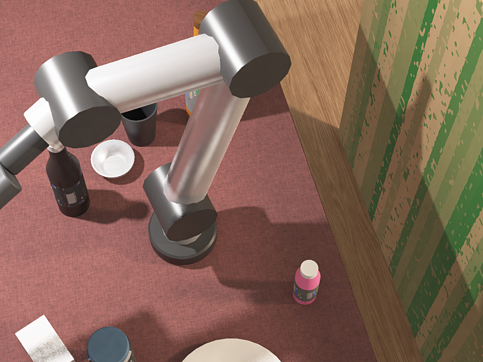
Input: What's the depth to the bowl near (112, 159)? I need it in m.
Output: 1.83 meters
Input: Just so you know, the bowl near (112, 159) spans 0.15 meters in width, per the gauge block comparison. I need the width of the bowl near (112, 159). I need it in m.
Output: 0.15 meters
